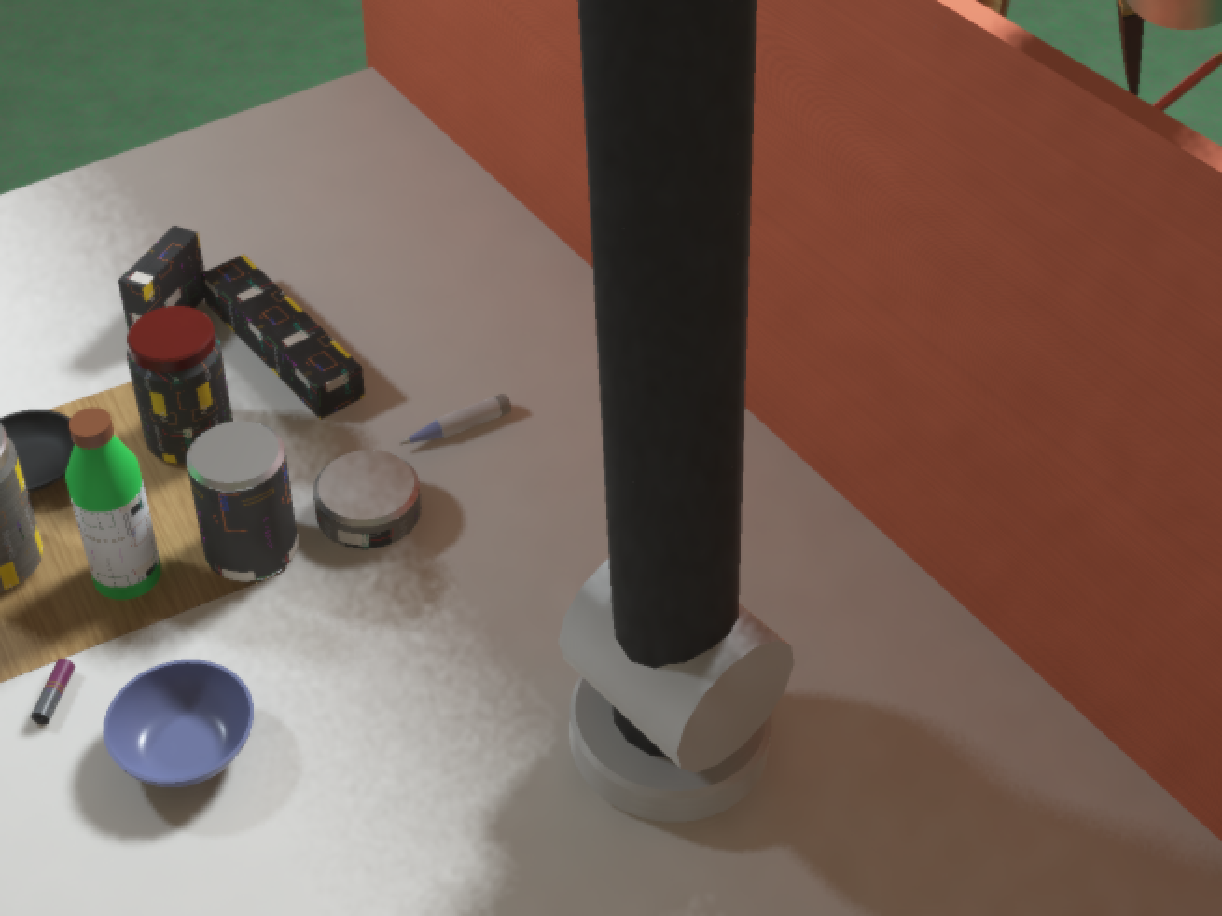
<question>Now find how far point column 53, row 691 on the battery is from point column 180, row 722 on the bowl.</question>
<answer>around 0.1 metres</answer>
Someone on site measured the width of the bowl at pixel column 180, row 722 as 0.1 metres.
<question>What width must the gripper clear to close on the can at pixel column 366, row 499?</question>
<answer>around 0.08 metres</answer>
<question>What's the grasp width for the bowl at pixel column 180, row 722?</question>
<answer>0.1 metres</answer>
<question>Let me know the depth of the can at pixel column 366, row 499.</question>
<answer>around 1.35 metres</answer>
